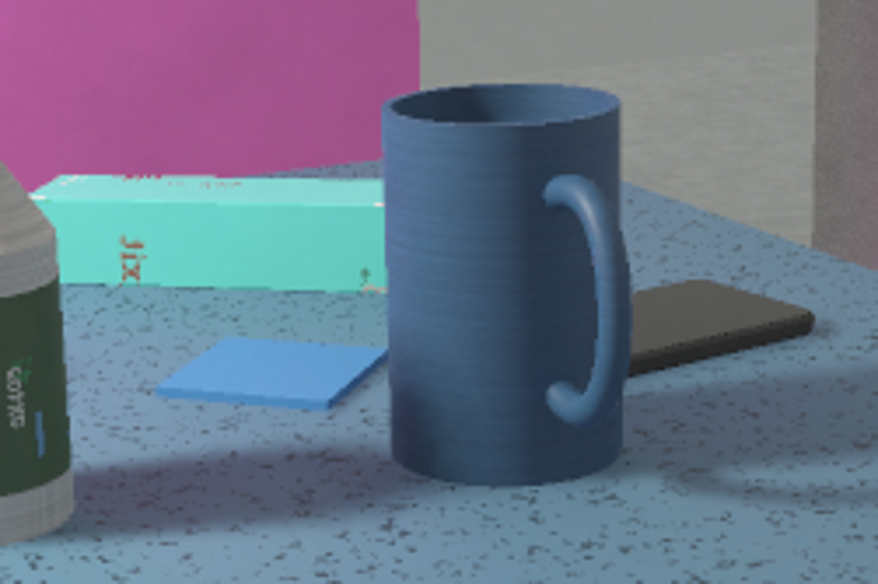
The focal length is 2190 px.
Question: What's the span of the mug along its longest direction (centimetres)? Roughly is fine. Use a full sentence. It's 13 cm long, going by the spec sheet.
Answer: The overall length of the mug works out to 13 cm.

